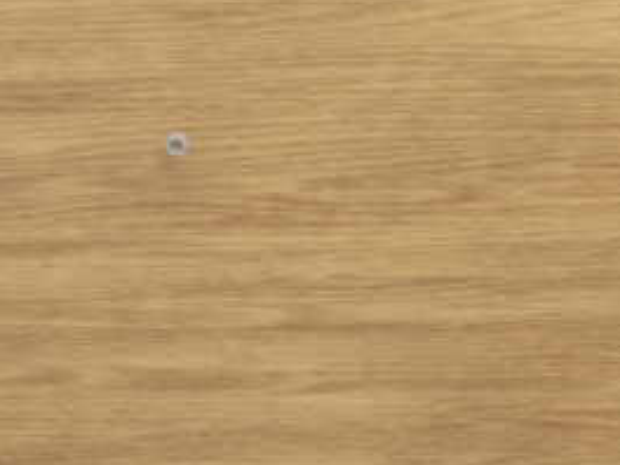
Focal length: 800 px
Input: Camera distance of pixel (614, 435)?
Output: about 45.3 centimetres
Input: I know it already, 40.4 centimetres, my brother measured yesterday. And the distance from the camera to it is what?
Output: 40.4 centimetres
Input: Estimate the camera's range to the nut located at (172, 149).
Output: about 33.6 centimetres
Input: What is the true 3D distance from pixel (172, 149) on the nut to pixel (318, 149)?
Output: about 6.2 centimetres
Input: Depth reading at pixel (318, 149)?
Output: about 33.9 centimetres
